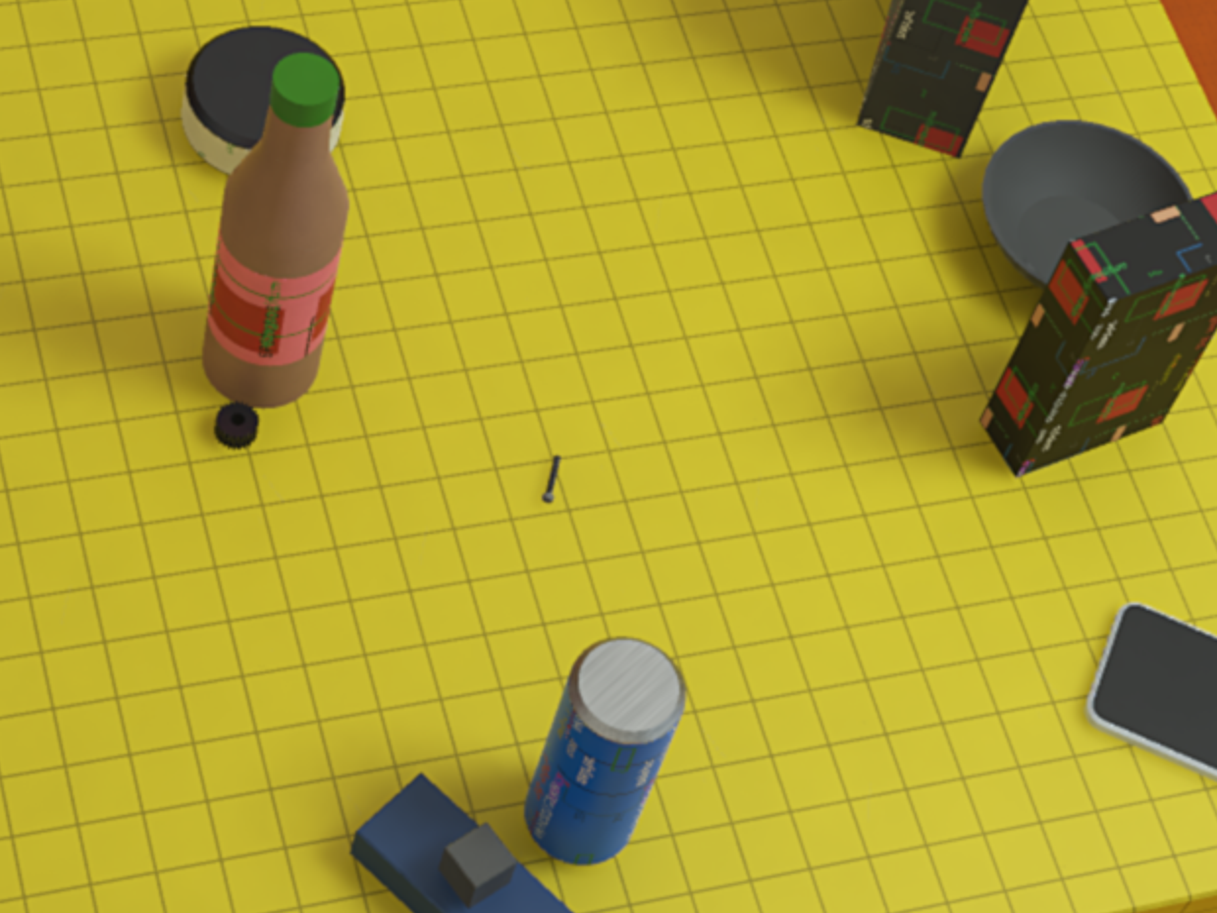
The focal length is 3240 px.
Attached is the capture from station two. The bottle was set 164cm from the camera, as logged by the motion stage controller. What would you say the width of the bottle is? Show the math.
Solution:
Distance from the camera = 164.0 cm (your figure)
Edges: (221, 220), (343, 240)
Size in the image = sqrt((343 - 221)^2 + (240 - 220)^2) = 124 px
Actual size = distance from the camera * size in the image / focal length = 164.0 * 124 / 3240 = 6.3 cm
